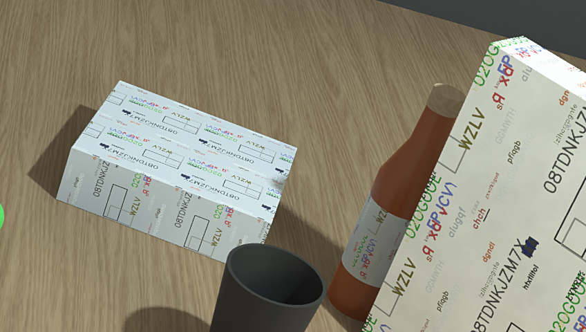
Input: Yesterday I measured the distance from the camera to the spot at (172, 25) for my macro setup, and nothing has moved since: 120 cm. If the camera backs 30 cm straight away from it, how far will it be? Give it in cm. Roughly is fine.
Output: 150
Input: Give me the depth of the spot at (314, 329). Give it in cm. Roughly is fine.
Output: 85
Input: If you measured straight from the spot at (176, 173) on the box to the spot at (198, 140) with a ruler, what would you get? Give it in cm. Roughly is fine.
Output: 6
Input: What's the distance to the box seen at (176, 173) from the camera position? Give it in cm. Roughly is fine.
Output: 88
